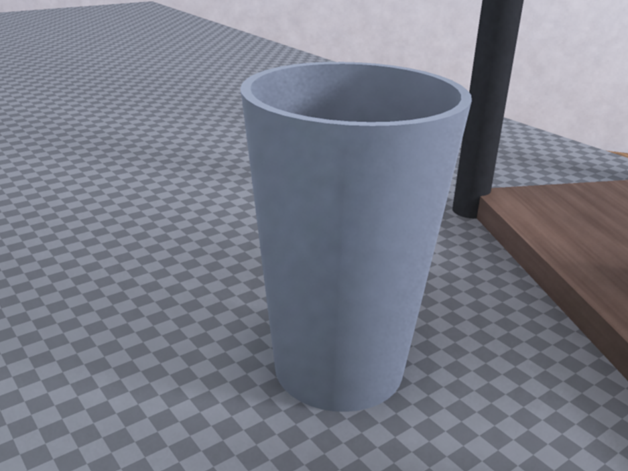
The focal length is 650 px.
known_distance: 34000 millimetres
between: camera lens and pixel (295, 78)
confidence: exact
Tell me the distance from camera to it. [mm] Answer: I think there's been a mix-up: it looks like 225 millimetres, not 34000 millimetres.
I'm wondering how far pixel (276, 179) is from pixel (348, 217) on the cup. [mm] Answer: 24 millimetres
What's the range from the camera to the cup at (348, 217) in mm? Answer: 185 millimetres
